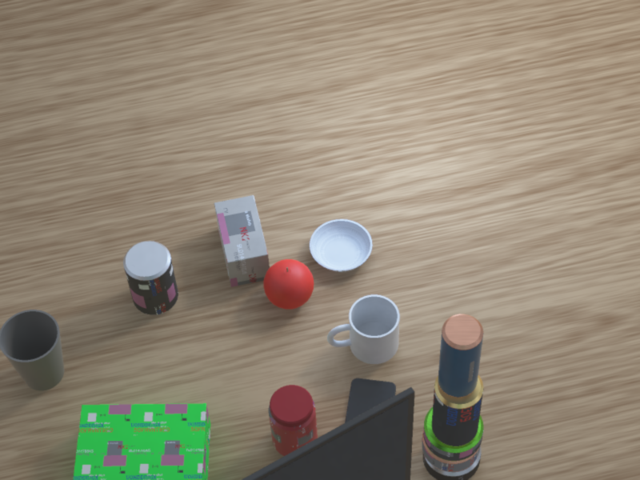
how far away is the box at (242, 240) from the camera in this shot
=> 2.18 m
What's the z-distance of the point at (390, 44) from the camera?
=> 2.51 m
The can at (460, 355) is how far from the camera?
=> 1.74 m
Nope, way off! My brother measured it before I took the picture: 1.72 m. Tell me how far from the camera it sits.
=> 1.72 m
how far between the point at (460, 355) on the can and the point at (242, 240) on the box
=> 0.55 m
